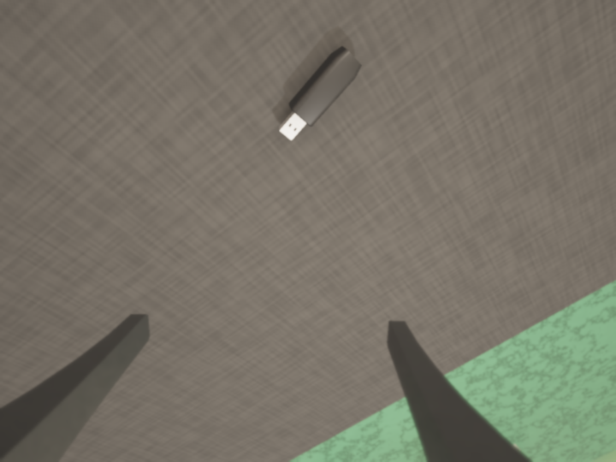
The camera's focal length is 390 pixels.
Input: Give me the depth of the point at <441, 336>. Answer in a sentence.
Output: It's 34.3 cm away.
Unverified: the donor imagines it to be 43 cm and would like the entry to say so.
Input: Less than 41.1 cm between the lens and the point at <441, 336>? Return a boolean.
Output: True
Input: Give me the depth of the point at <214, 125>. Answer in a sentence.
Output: I'd estimate 19.8 cm.
